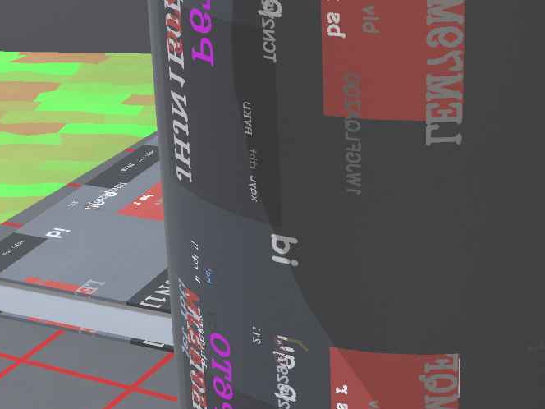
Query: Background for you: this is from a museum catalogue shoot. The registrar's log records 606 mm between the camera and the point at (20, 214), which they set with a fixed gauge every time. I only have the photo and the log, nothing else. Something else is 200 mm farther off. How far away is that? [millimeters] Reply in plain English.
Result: Going by the figure you gave, it's 806 mm.
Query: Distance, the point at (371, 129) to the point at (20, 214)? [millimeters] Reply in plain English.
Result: 386 mm
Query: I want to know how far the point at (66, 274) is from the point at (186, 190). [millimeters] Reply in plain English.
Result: I get 254 mm.
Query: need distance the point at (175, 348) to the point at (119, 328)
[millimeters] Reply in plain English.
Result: It comes to 205 mm.
